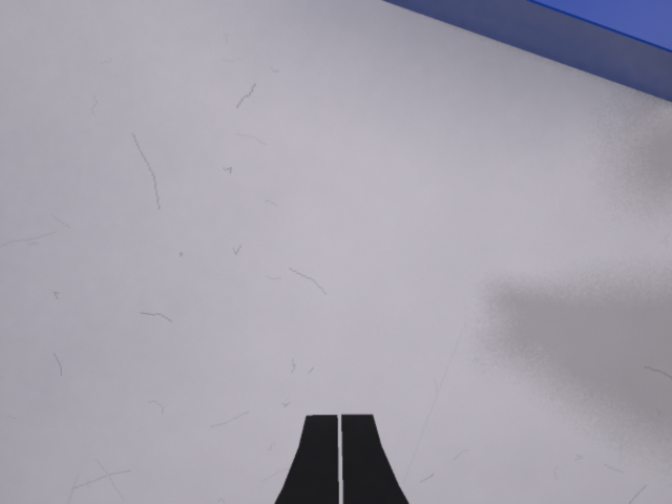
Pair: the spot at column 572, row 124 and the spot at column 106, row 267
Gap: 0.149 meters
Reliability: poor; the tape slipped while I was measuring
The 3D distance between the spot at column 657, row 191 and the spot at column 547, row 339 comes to 0.074 meters.
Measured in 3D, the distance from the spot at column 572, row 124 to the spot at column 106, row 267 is 0.193 meters.
